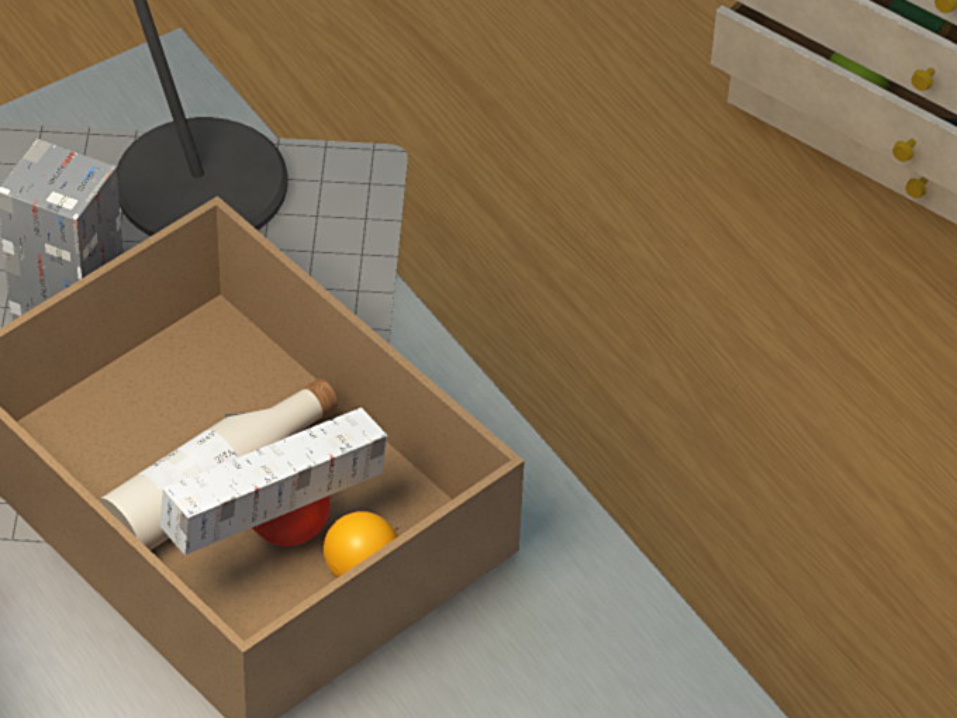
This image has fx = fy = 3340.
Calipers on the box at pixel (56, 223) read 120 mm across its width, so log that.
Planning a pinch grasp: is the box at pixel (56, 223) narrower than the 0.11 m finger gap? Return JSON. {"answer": false}
